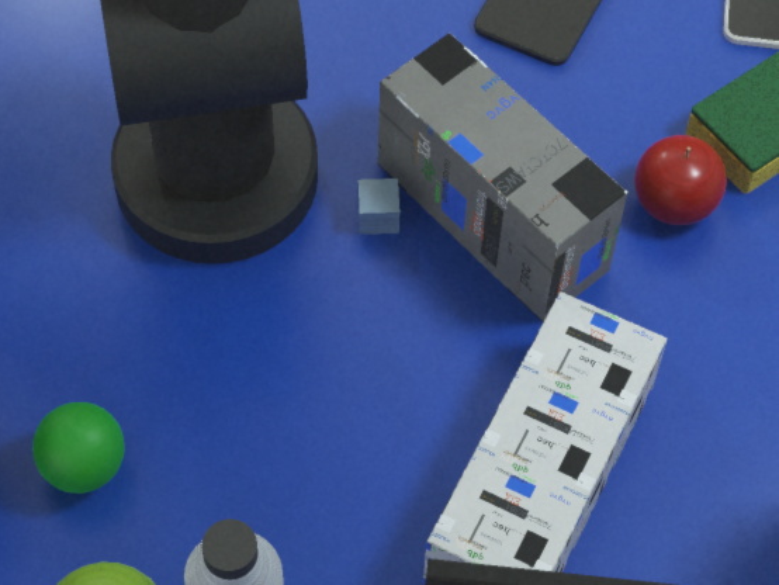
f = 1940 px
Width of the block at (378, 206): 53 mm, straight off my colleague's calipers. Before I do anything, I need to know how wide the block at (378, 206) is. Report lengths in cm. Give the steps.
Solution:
True size = 5.3 cm (from the question)
No estimate is needed, so the answer is 5.3 cm.
